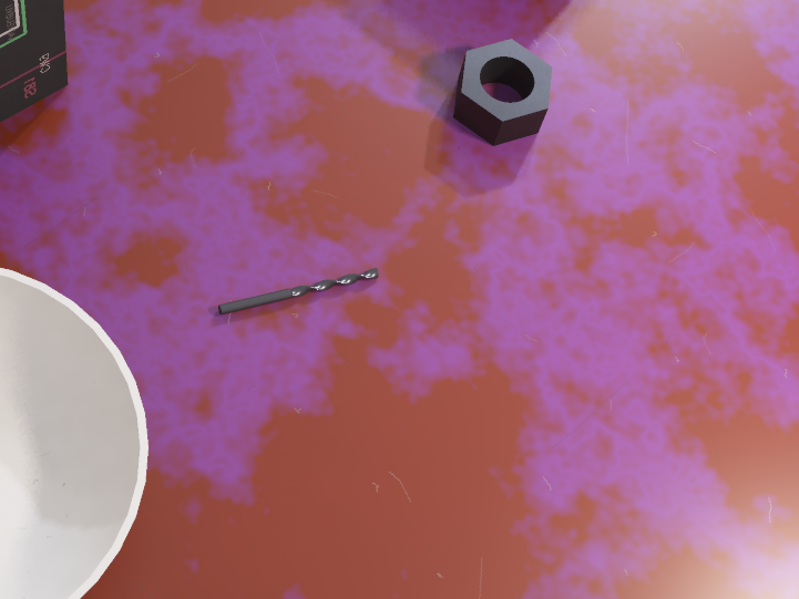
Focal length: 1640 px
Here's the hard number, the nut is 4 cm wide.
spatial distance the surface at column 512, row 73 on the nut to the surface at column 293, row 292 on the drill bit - 15 cm
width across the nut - 4 cm
